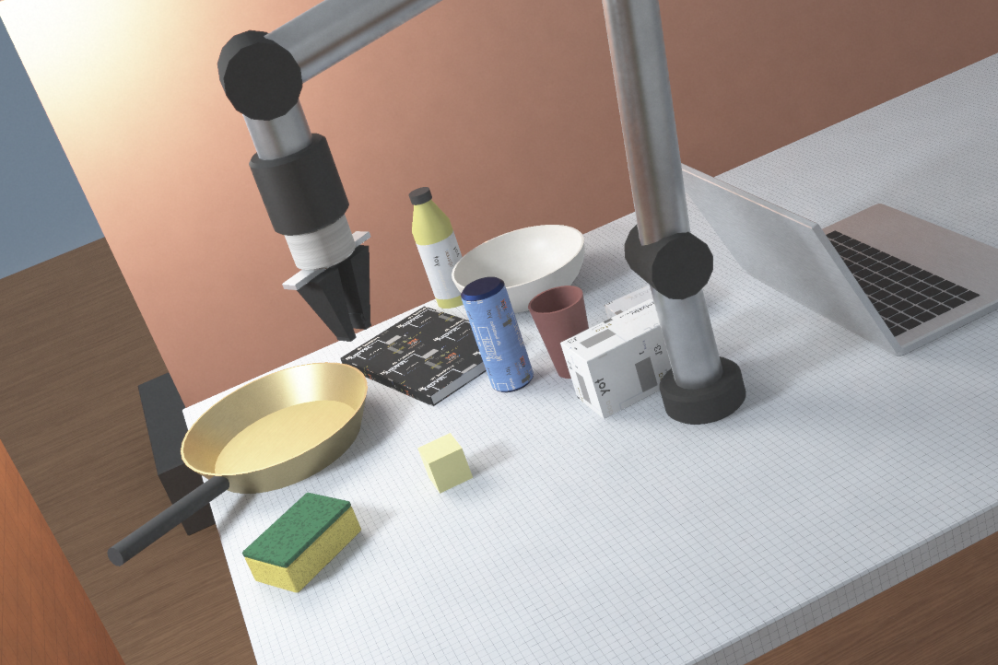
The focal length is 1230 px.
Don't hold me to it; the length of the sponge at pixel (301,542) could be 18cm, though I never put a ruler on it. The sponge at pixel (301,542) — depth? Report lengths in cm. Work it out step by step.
Real size ≈ 12.0 cm
Endpoints: (259, 582), (346, 501)
Apparent size = √((346 − 259)² + (582 − 501)²) = 119 px
Distance = focal length × real size / apparent size = 1230 × 12.0 / 119 = 124.0 cm
